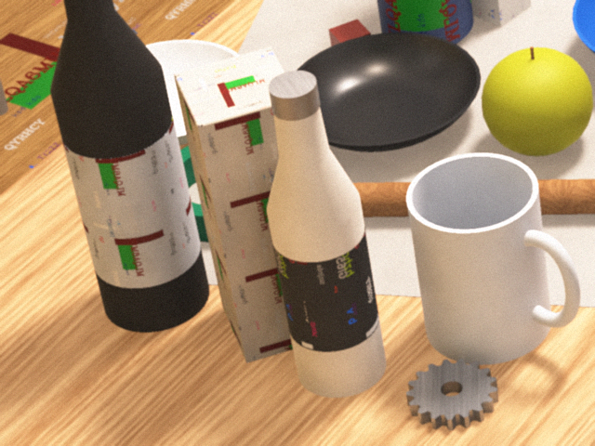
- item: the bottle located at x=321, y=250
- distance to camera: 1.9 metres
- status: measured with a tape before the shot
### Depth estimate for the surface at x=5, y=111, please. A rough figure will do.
~4 metres

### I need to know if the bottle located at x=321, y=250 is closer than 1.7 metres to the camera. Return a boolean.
false

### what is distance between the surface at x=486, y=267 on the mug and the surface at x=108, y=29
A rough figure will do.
~0.4 metres

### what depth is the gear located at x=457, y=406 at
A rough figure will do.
~1.9 metres

